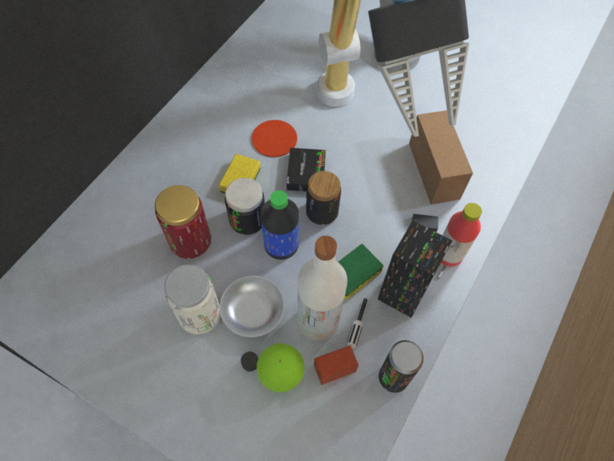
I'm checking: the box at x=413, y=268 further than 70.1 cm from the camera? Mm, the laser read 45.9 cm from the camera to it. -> No
